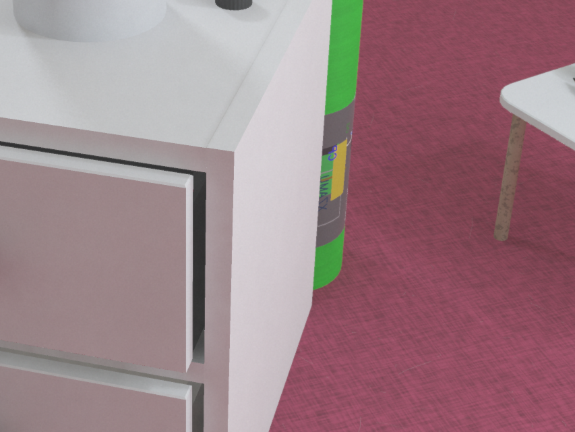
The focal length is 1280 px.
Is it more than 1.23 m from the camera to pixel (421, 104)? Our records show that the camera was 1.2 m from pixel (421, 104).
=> no
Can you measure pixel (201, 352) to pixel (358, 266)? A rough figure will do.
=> It comes to 0.33 m.
